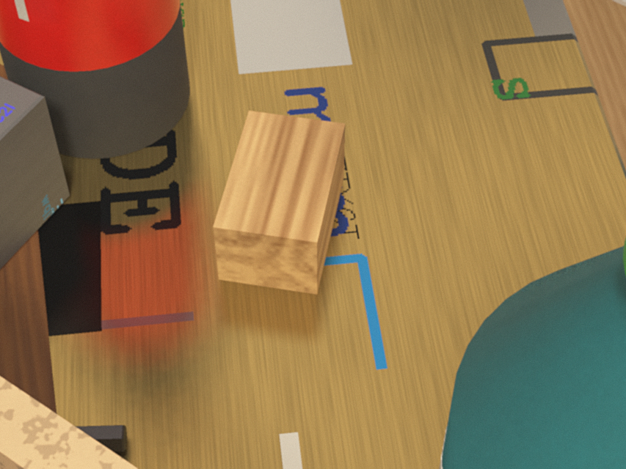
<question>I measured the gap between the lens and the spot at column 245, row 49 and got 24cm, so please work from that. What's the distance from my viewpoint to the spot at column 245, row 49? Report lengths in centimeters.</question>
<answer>24 centimetres</answer>
